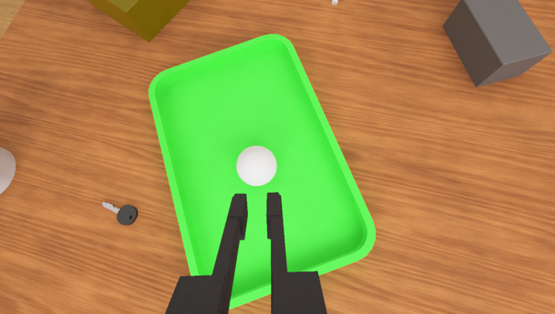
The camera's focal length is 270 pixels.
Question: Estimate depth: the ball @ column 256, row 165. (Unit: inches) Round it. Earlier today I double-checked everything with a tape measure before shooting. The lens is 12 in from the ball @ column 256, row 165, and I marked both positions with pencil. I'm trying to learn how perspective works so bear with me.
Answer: 12

